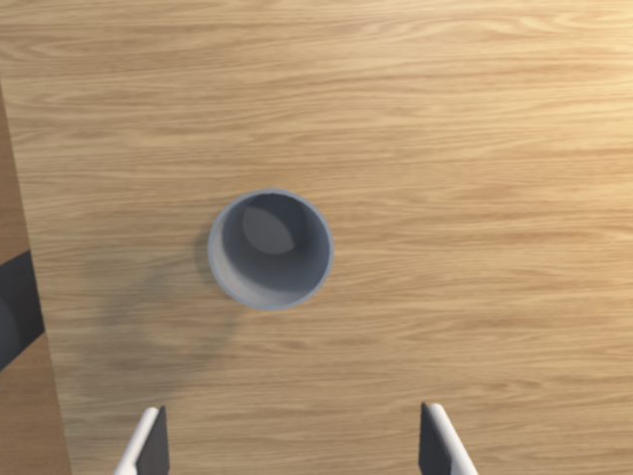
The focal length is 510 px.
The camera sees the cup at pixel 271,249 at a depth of 17.7 inches.
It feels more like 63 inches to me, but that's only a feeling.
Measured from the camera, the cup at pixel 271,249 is 17.7 inches away.
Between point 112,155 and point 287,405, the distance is 11.1 inches.
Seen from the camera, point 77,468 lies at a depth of 19.5 inches.
